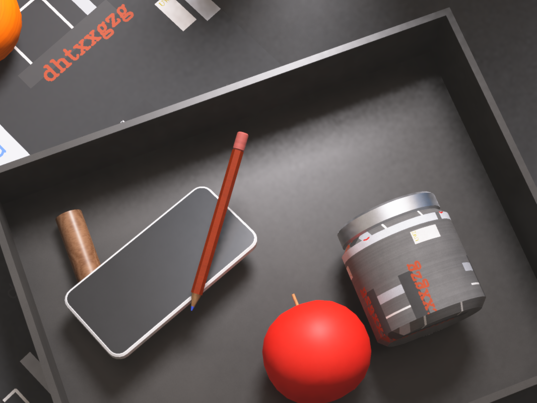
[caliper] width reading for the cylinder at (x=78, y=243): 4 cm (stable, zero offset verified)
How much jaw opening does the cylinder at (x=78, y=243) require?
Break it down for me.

Real size: about 4.0 cm (your figure)
Answer: 4.0 cm
